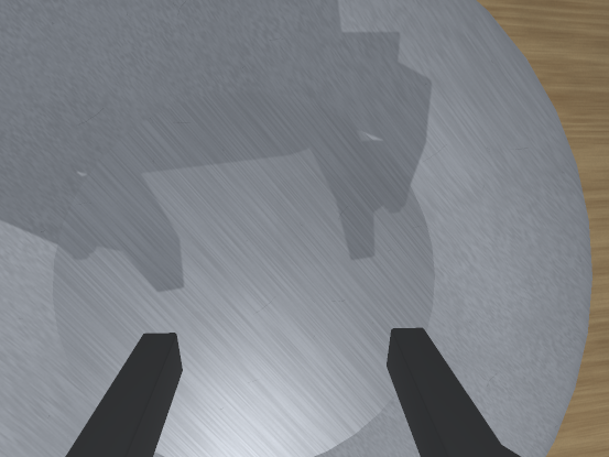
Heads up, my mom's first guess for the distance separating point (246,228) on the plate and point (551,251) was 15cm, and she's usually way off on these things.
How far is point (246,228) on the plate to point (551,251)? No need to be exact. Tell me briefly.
11cm
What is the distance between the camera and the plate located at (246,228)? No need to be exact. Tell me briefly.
13cm from the camera.
